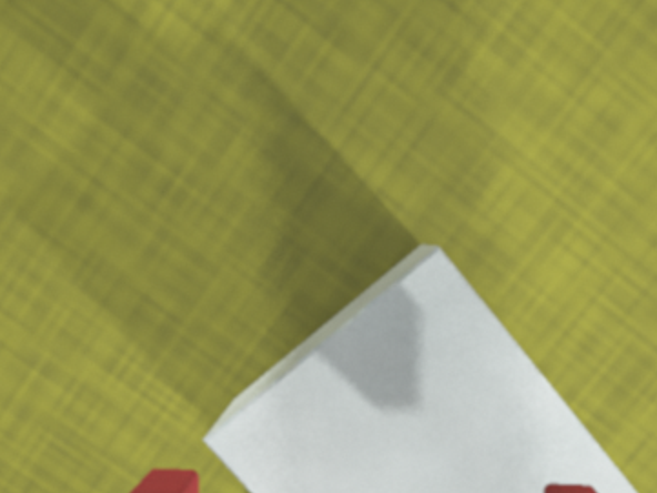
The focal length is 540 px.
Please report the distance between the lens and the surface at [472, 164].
16.1 centimeters
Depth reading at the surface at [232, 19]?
16.5 centimeters
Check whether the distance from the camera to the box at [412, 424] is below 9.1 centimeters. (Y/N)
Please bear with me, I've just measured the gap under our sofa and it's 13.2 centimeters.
N
